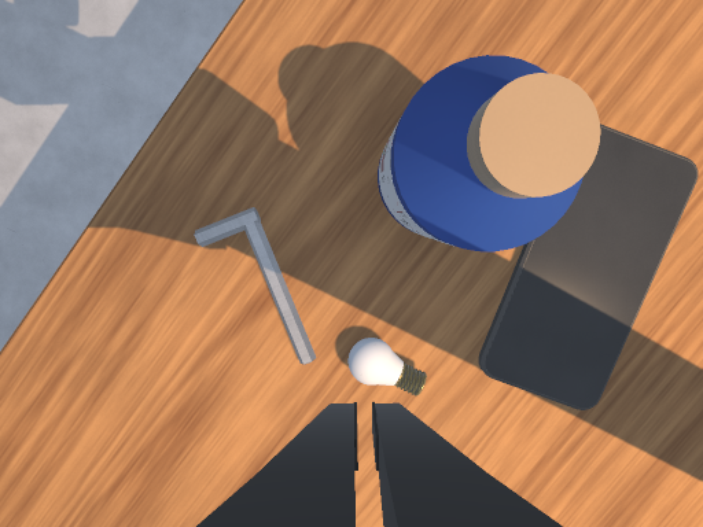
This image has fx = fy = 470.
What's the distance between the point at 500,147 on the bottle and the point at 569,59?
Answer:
roughly 169 mm
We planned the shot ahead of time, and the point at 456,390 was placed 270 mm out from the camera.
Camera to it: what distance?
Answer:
270 mm
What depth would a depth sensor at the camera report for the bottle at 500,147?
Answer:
roughly 119 mm
